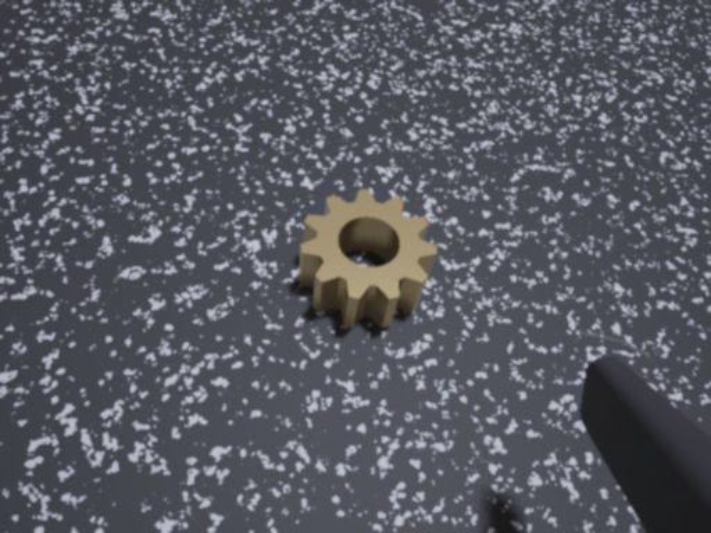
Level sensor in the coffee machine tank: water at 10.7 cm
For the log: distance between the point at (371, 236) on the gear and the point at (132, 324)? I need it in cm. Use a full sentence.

Going straight from the point at (371, 236) on the gear to the point at (132, 324) covers 5.6 cm.

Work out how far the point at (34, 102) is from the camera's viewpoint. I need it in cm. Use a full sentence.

The point at (34, 102) is at a depth of 16.3 cm.

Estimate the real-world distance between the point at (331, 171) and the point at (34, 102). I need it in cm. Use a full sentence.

The 3D distance between the point at (331, 171) and the point at (34, 102) comes to 8.1 cm.

